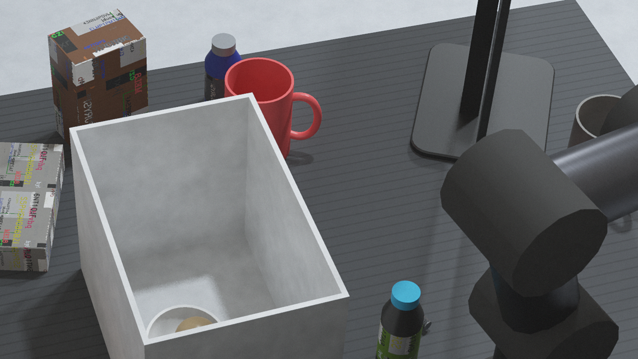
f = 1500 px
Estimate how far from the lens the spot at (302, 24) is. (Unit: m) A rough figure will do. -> Roughly 3.5 metres
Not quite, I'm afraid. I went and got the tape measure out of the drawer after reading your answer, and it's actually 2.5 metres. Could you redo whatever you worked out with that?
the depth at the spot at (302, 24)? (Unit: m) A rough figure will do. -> 2.5 metres
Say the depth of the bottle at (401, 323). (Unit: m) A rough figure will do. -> Roughly 1.1 metres
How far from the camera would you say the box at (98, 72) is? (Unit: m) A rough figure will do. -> Roughly 1.3 metres
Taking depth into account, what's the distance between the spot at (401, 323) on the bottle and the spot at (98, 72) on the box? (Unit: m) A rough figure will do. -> Roughly 0.3 metres
